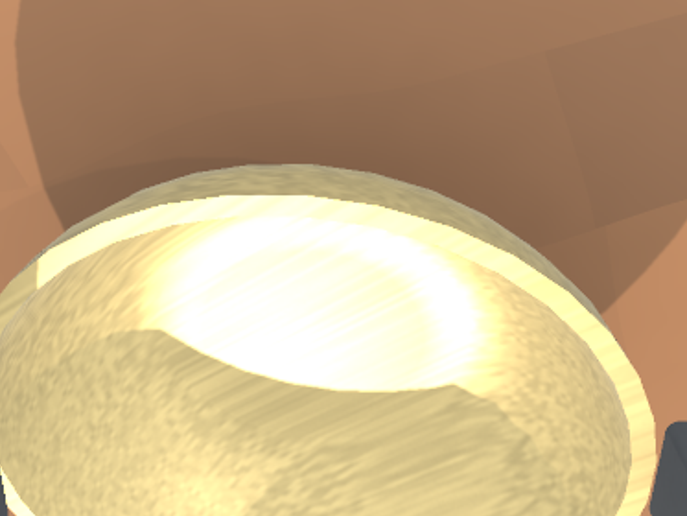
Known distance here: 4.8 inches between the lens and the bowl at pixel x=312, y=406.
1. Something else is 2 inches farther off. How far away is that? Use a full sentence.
That would be 6.8 inches.
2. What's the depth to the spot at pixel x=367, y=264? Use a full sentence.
Along the camera's viewing axis, the spot at pixel x=367, y=264 is 4.2 inches out.
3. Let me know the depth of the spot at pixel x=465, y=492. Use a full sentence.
The spot at pixel x=465, y=492 sits 4.8 inches from the camera.
